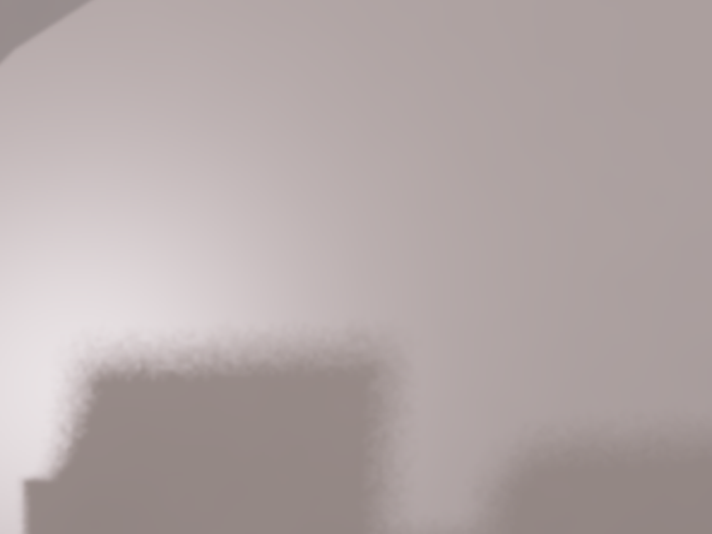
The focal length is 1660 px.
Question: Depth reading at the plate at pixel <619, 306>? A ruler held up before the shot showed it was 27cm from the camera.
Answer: 27cm.

